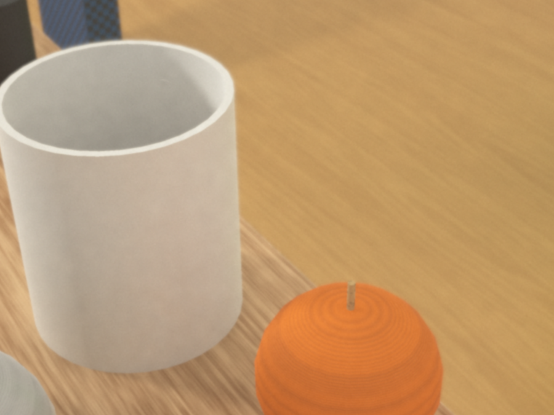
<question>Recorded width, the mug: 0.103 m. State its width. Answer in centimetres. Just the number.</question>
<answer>10.3</answer>
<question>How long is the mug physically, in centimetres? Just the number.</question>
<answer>16.1</answer>
